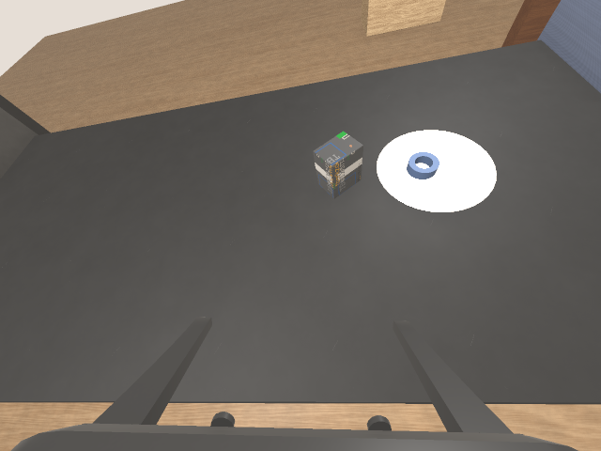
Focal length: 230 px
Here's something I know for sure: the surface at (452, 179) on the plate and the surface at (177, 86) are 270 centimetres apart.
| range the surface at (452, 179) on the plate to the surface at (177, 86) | 270 centimetres |
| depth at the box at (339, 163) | 40.1 centimetres |
